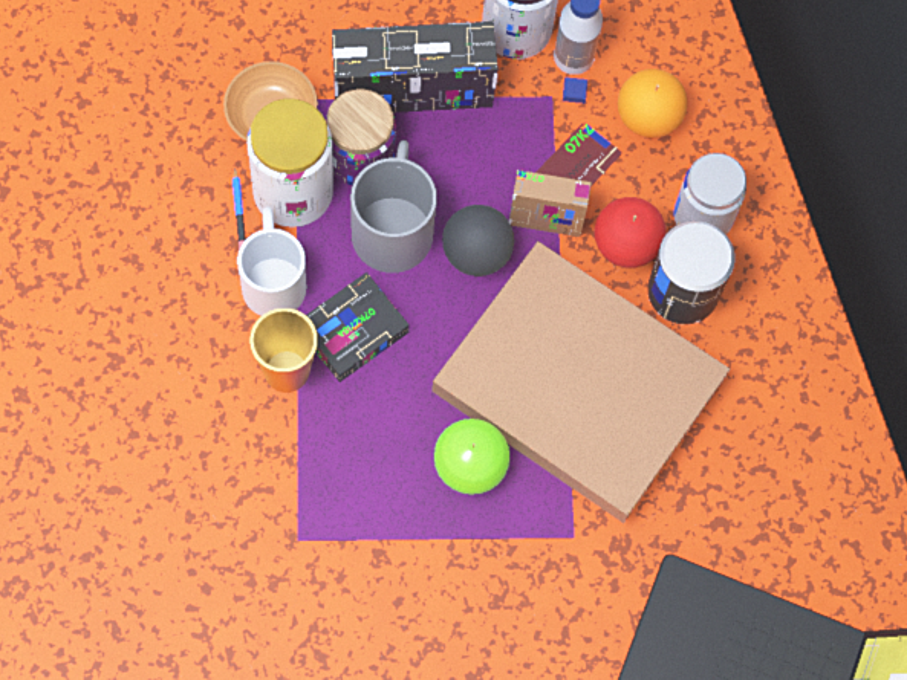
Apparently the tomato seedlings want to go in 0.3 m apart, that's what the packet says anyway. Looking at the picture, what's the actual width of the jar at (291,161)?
0.08 m.
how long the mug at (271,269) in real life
0.1 m.
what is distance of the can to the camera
2.17 m.
